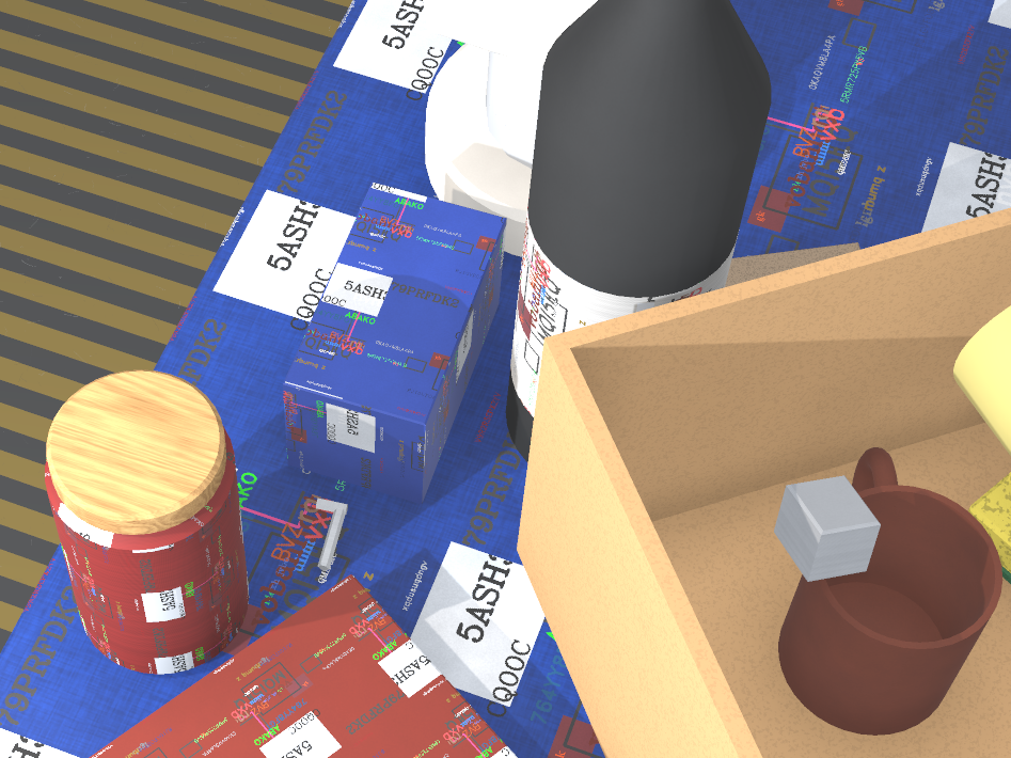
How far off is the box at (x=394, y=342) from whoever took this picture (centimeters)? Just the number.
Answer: 91.1
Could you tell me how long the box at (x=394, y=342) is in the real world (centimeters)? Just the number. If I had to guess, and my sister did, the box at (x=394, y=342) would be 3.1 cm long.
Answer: 13.9
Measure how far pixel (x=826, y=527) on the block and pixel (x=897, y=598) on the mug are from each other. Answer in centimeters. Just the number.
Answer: 13.5
